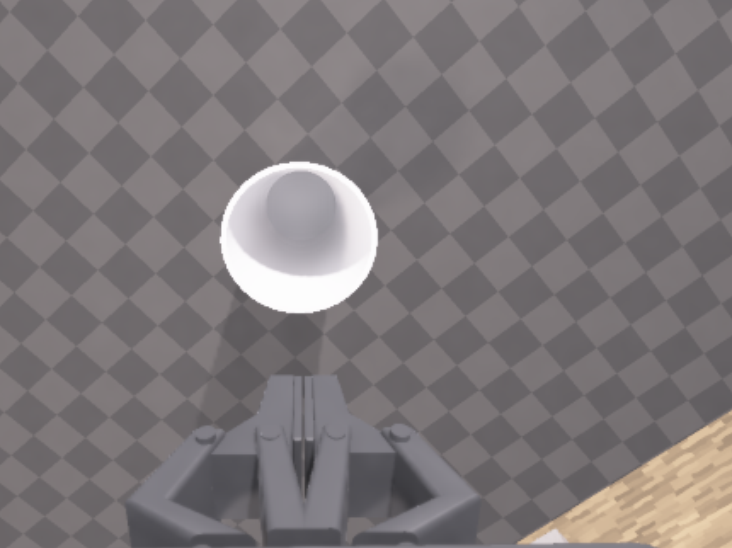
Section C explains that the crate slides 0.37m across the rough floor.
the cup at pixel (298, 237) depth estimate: 0.349m
